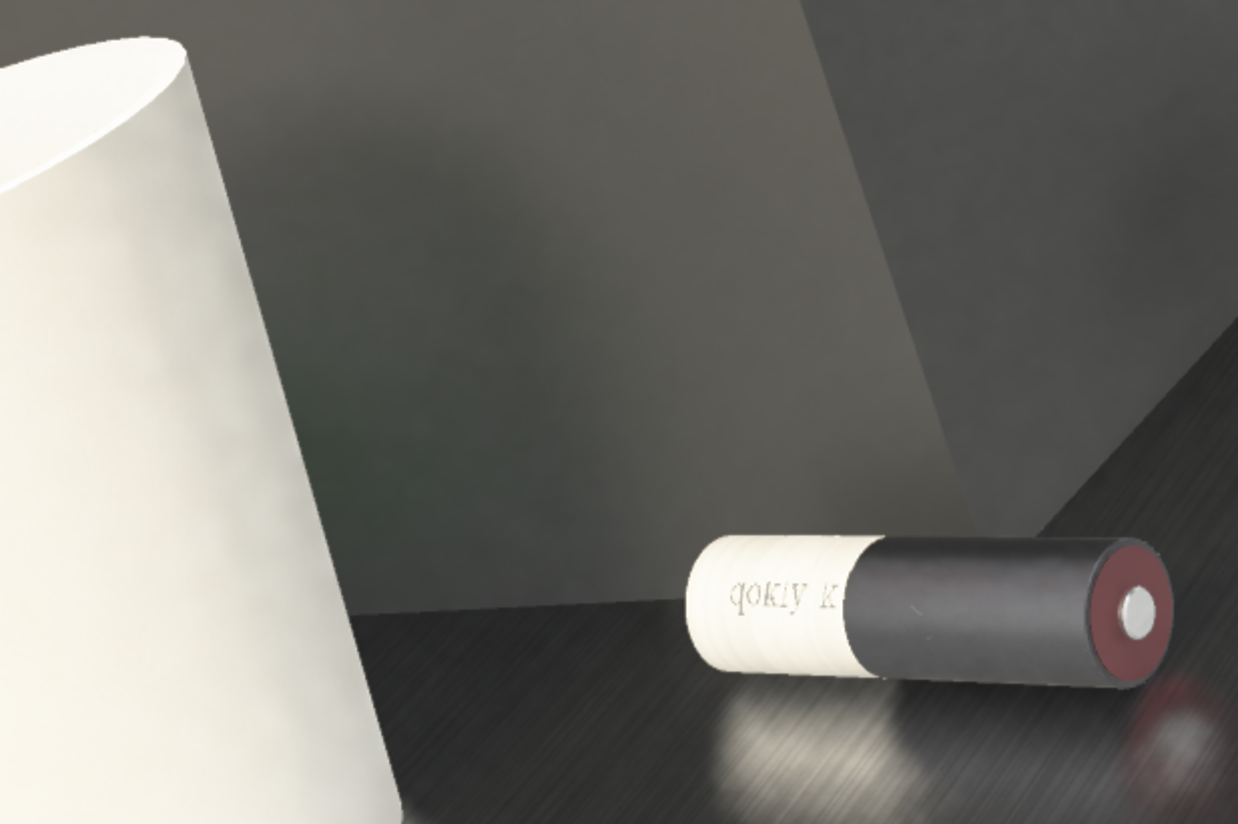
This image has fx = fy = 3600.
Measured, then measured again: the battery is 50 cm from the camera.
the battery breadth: 2 cm
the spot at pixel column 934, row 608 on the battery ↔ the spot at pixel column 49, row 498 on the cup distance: 12.3 cm
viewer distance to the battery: 50 cm
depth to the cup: 48.3 cm
